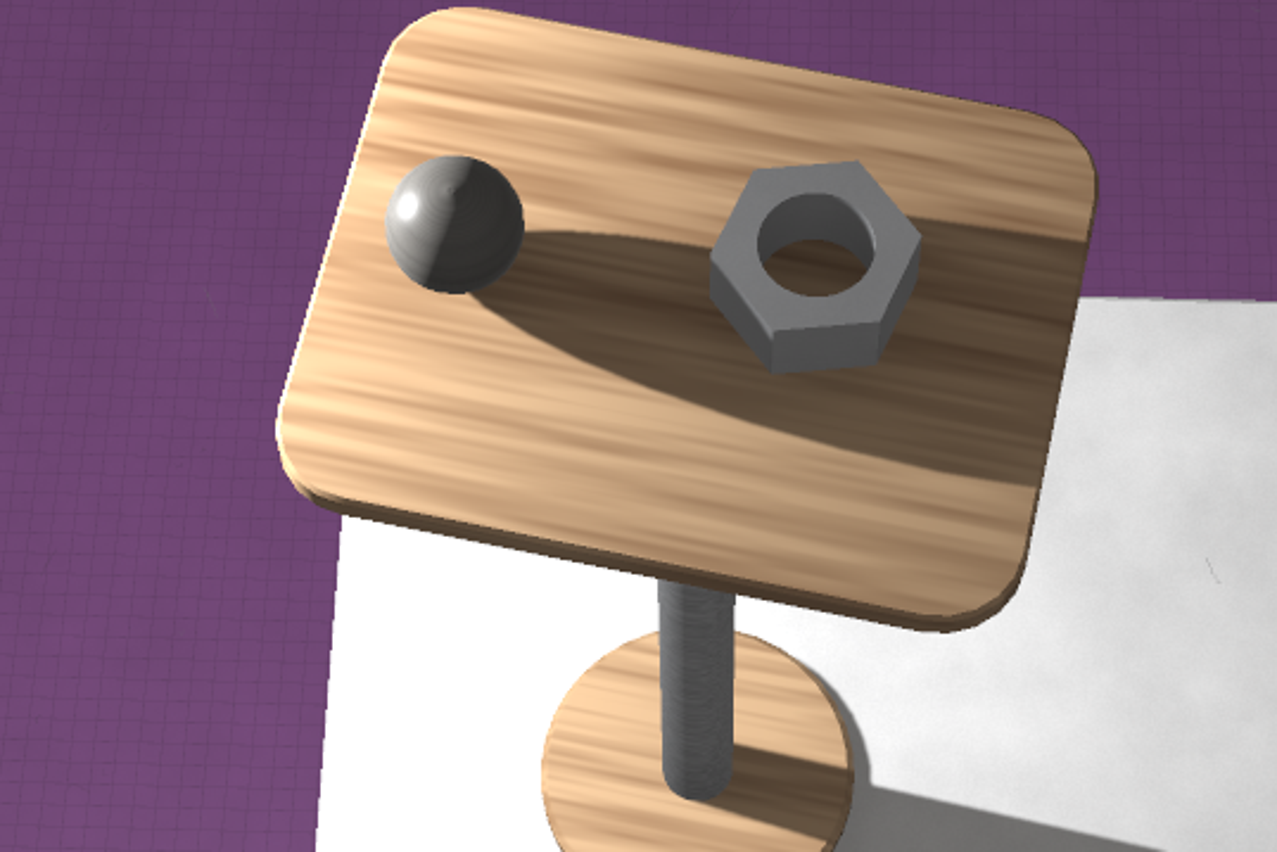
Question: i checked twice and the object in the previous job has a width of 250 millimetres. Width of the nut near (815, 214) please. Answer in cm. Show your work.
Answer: Depth ≈ 82.0 cm
Edges: (711, 276), (917, 258)
Apparent size = sqrt((917 - 711)^2 + (276 - 258)^2) = 207 px
Focal length ≈ 3930 px
Actual size = depth * apparent size / focal length = 82.0 * 207 / 3930 = 4.3 cm
